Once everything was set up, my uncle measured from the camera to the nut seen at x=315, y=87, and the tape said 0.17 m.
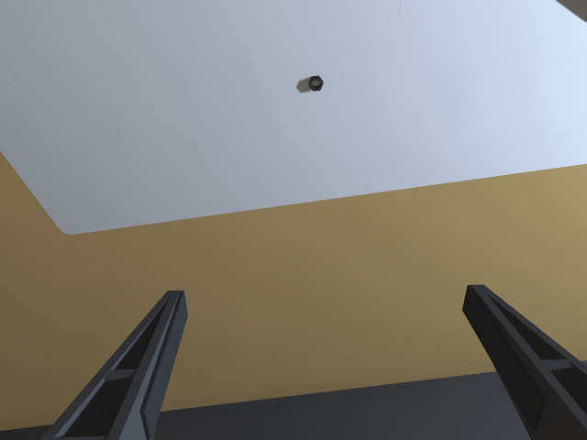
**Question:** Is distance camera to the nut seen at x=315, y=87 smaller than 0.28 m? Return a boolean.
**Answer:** true

